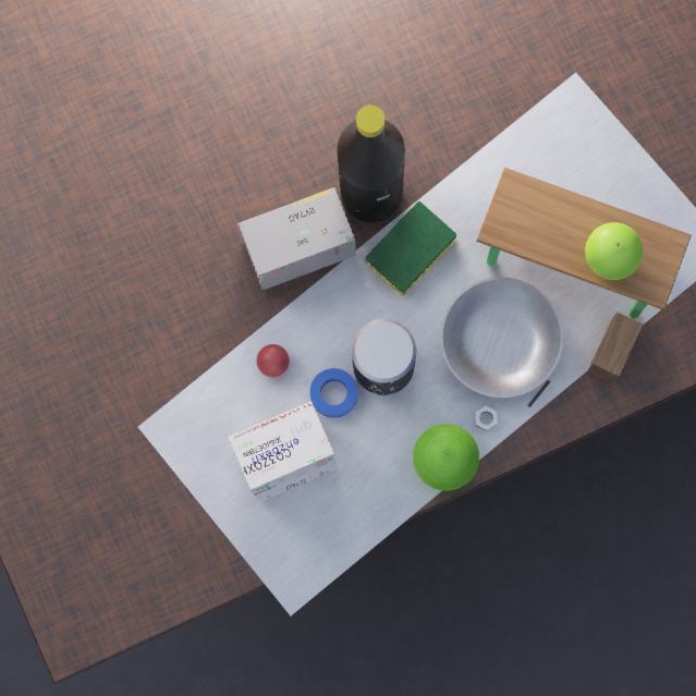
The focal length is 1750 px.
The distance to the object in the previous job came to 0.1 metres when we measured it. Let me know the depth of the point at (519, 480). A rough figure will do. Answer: 3 metres
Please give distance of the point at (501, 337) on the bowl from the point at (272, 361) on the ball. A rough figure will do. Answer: 0.3 metres
